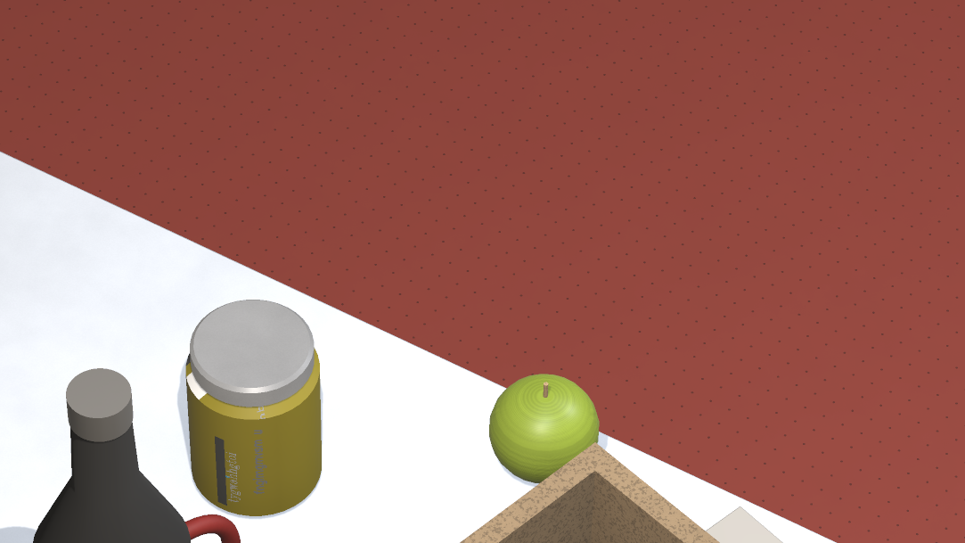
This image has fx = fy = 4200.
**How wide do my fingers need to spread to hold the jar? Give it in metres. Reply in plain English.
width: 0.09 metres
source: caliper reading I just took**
It's 0.09 metres.

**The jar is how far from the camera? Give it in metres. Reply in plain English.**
That's 2.85 metres.

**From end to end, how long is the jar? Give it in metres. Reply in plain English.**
0.16 metres end to end.

